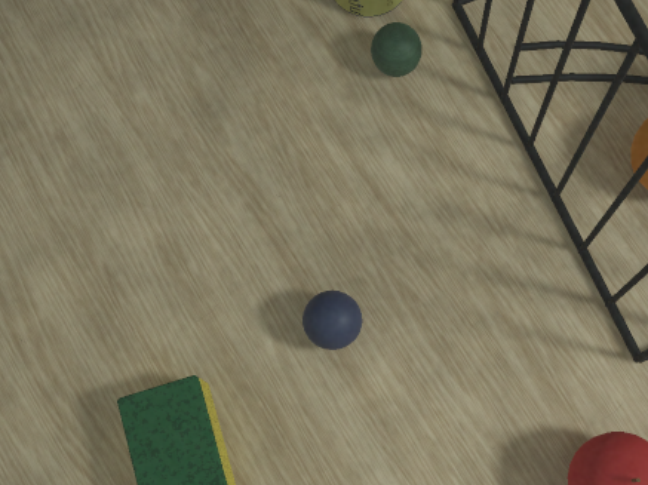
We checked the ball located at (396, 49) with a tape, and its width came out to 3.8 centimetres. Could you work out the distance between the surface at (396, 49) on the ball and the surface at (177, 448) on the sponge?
The straight-line distance between the surface at (396, 49) on the ball and the surface at (177, 448) on the sponge is 32.9 centimetres.
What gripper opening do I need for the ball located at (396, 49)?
The physical width of the ball located at (396, 49) comes out to 3.8 centimetres.
